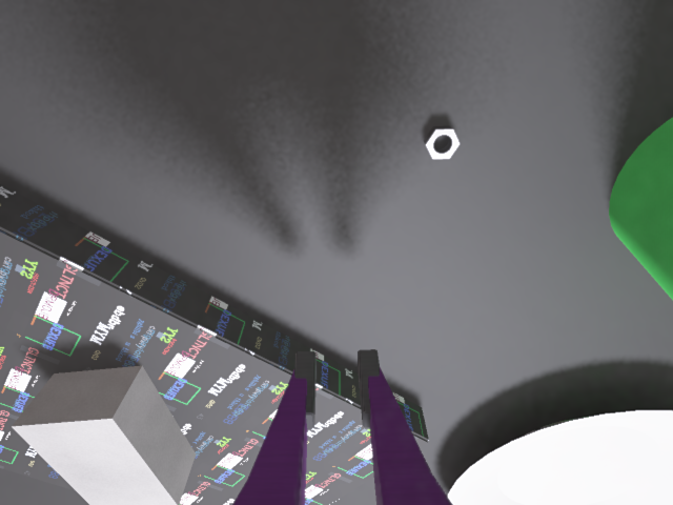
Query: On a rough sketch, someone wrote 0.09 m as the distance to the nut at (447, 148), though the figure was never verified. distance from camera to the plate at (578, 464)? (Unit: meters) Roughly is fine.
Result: Around 0.23 m.
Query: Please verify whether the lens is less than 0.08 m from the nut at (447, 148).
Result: No.
